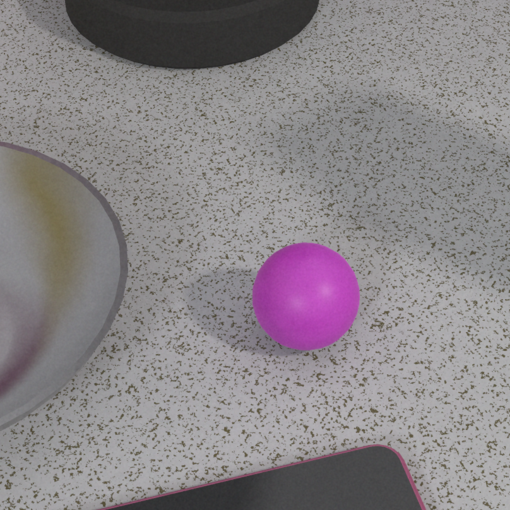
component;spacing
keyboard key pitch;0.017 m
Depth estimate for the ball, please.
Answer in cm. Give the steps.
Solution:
Real size ≈ 4.2 cm
Edge pixels: (252, 296), (359, 296)
Size in pixels = 359 − 252 = 107 px
Focal length ≈ 1190 px
Depth = focal length × real size ÷ size in pixels = 1190 × 4.2 ÷ 107 = 46.7 cm
